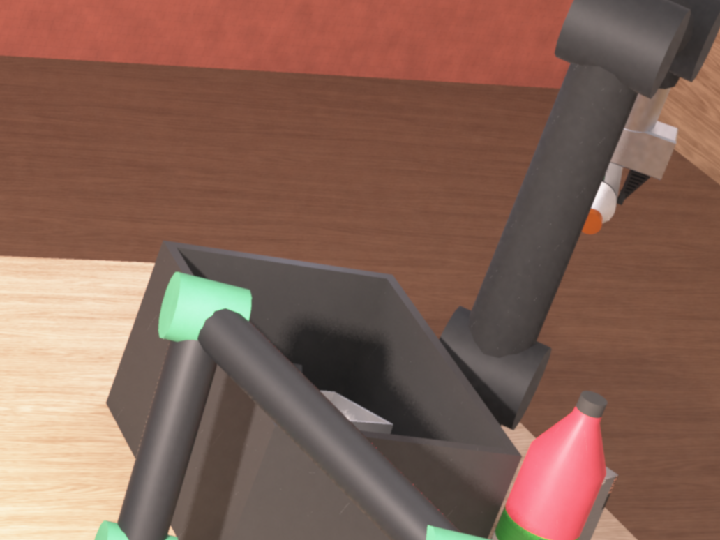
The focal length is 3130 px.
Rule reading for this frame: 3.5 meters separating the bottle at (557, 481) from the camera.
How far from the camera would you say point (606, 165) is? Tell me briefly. The distance between the lens and point (606, 165) is 3.69 meters.
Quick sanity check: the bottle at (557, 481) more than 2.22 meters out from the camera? yes
